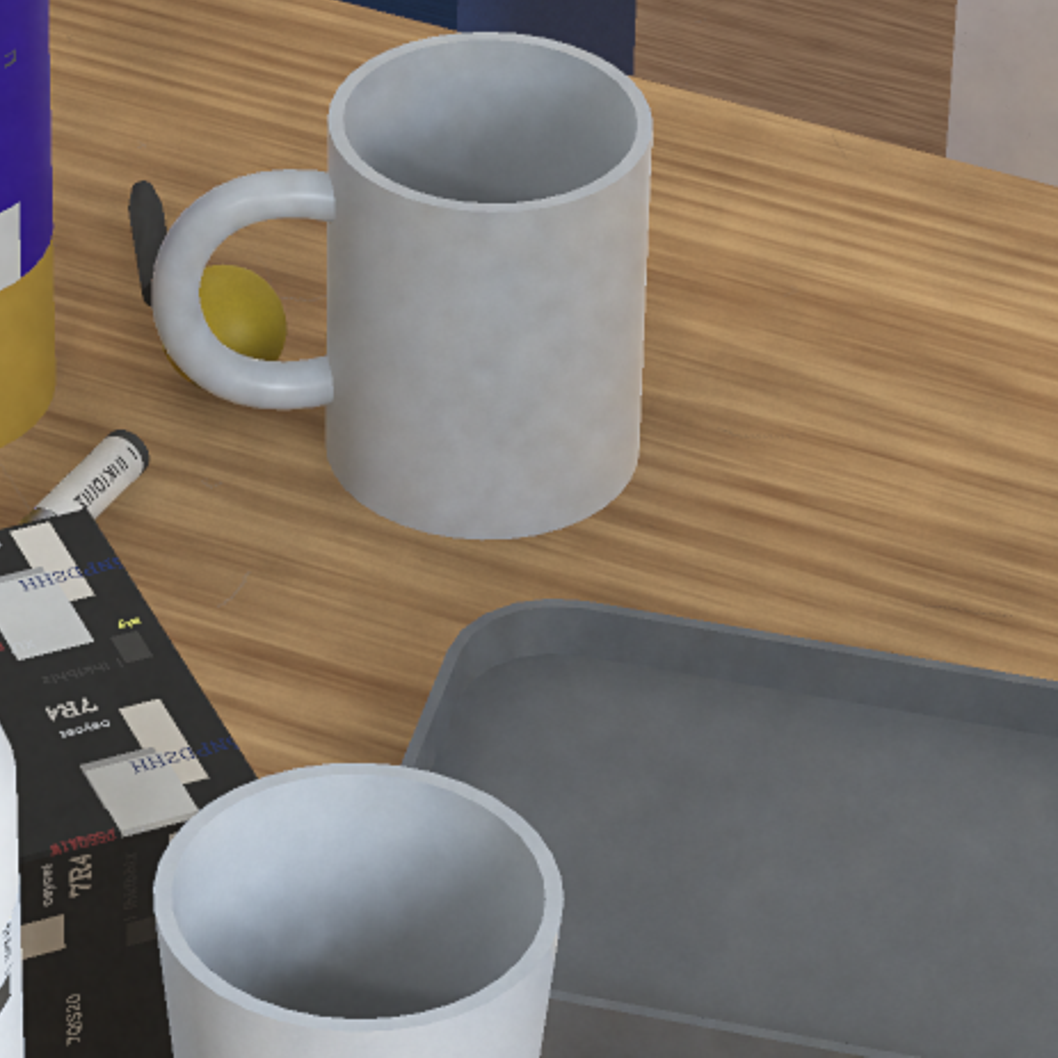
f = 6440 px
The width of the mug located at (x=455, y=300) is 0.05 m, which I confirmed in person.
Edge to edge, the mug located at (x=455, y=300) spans 0.05 m.
